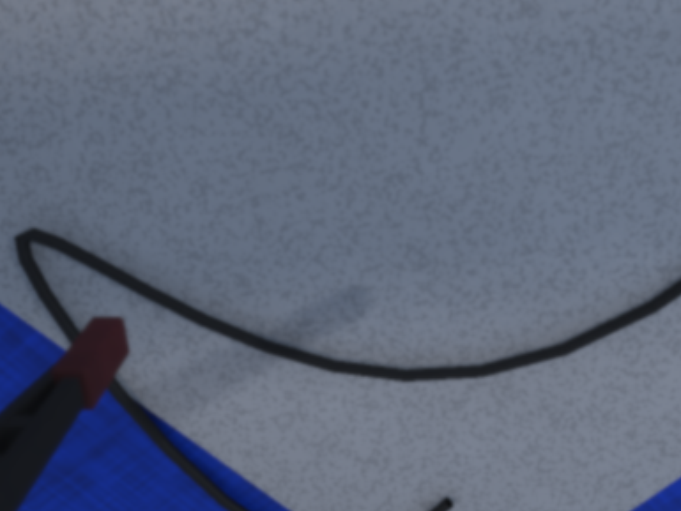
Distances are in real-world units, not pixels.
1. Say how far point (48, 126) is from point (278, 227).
66 mm.
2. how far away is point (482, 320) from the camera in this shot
213 mm.
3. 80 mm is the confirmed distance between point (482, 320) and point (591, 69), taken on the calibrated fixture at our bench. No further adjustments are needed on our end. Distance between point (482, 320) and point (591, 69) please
80 mm.
